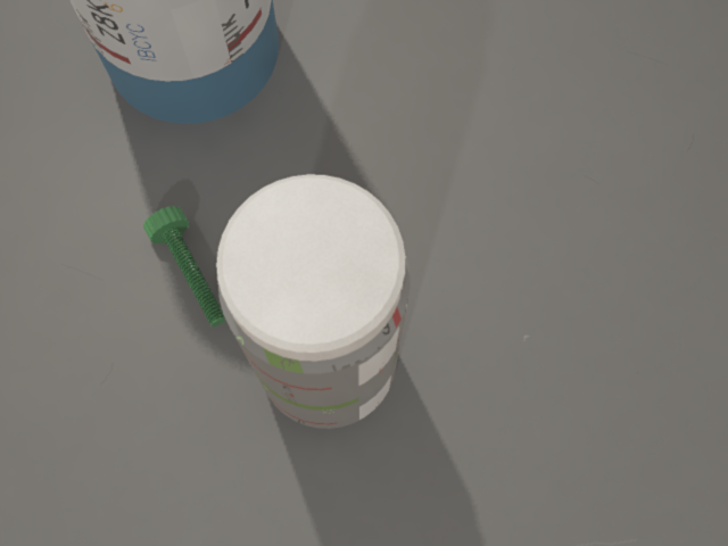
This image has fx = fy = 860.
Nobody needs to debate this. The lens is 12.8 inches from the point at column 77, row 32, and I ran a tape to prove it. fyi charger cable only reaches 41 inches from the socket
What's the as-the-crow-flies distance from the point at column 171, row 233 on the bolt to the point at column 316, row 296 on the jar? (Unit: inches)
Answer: 4.7
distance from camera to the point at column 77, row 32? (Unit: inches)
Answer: 12.8
